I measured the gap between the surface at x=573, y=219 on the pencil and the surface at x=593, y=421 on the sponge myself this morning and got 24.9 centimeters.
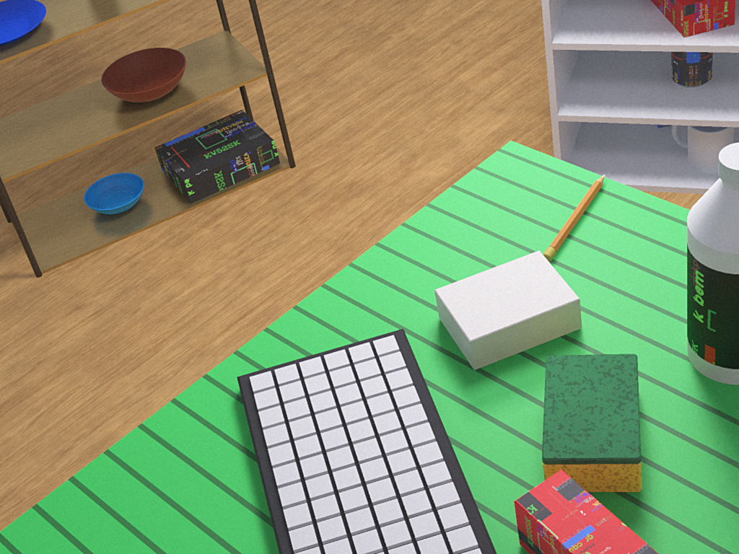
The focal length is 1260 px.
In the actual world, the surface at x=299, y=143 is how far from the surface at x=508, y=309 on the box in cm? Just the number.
182.4

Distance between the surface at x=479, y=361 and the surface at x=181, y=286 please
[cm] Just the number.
153.5

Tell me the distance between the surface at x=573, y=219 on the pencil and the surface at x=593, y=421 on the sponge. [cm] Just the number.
24.9

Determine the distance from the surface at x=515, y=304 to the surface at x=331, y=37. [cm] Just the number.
220

